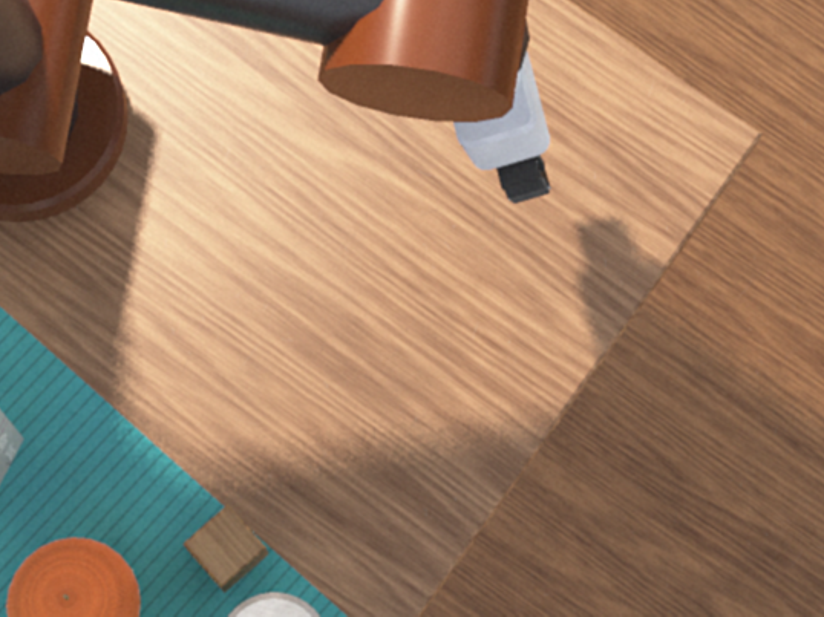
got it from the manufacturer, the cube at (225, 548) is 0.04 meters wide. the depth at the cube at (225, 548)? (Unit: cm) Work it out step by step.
Physical span ≈ 4.0 cm, as given
Endpoints: (204, 567), (249, 528)
Span in pixels = √((249 - 204)² + (567 - 528)²) = 60 px
Focal length ≈ 2990 px
Depth = focal length × physical span / span in pixels = 2990 × 4.0 / 60 = 199.3 cm
